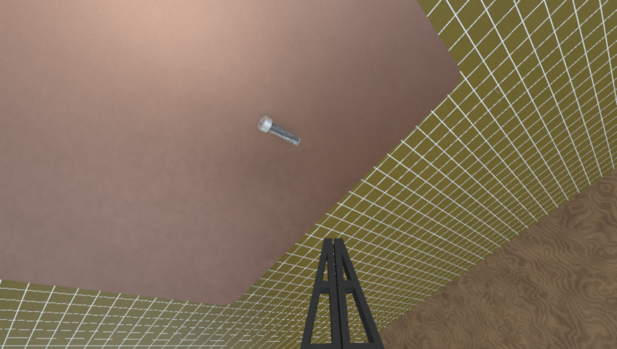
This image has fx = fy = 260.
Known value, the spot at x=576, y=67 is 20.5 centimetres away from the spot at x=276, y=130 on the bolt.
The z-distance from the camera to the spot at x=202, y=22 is 10.3 centimetres.
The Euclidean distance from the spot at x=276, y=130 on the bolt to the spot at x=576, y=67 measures 20.5 centimetres.
